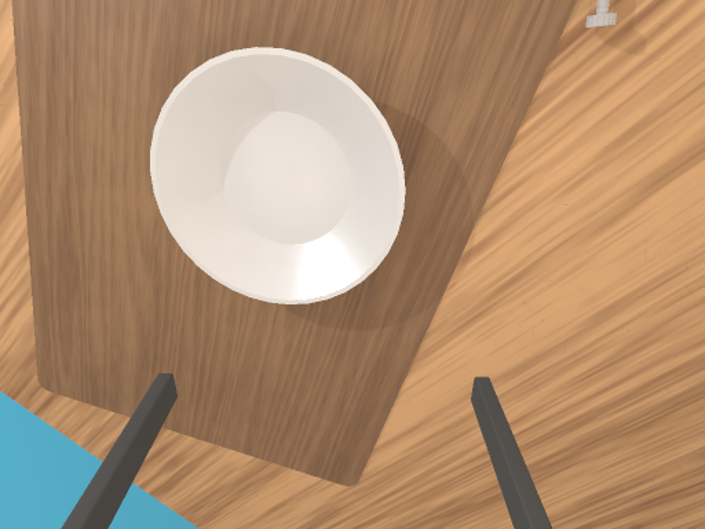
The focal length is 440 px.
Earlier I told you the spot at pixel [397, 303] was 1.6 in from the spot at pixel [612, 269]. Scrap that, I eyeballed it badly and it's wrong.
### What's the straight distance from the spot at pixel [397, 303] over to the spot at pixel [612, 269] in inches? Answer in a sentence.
From the spot at pixel [397, 303] to the spot at pixel [612, 269] it is 5.1 in.

